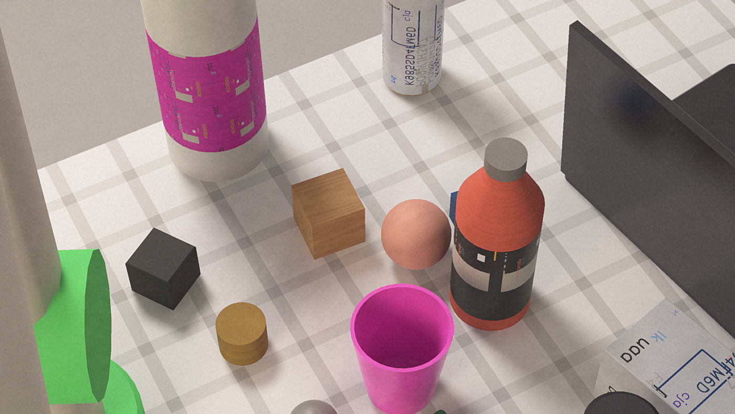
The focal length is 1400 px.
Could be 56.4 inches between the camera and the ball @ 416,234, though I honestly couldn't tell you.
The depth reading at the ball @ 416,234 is 43.2 inches.
